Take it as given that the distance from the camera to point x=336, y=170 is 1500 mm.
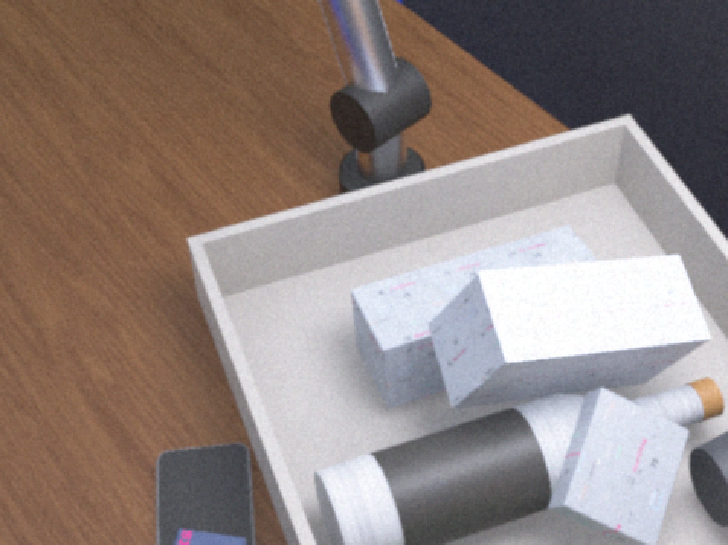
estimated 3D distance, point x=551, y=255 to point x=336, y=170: 332 mm
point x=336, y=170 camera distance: 1500 mm
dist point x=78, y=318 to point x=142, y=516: 265 mm
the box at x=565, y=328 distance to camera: 1087 mm
